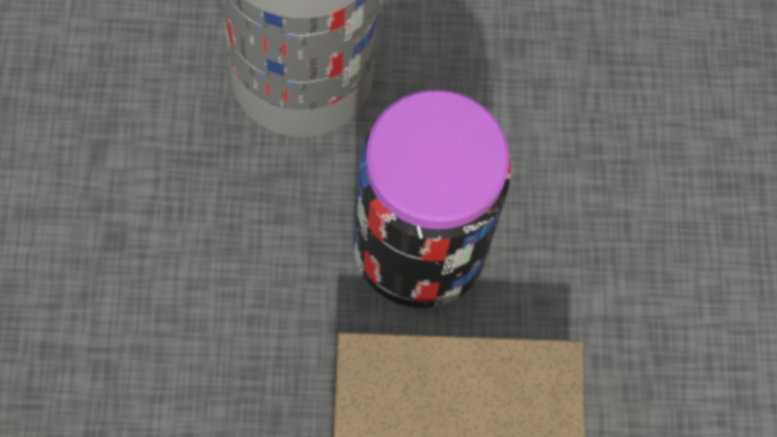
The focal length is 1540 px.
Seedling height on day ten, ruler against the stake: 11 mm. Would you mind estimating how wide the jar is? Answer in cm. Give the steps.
Depth: about 79.6 cm
Opposite edges: (357, 193), (503, 204)
Size in the image = sqrt((503 - 357)^2 + (204 - 193)^2) = 146 px
True size = depth * size in the image / focal length = 79.6 * 146 / 1540 = 7.5 cm
